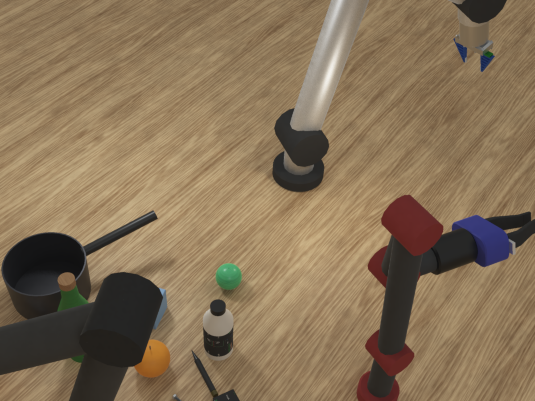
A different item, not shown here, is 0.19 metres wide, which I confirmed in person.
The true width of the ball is 0.06 metres.
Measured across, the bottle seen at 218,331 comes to 0.06 metres.
